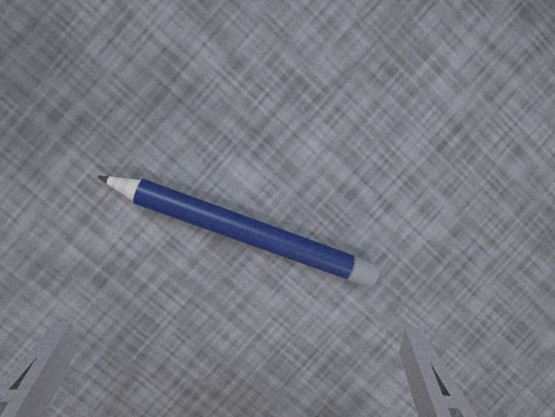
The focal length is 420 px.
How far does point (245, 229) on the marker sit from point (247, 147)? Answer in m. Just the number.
0.041
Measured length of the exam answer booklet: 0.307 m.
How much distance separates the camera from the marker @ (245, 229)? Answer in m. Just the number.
0.203
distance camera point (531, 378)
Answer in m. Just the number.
0.24
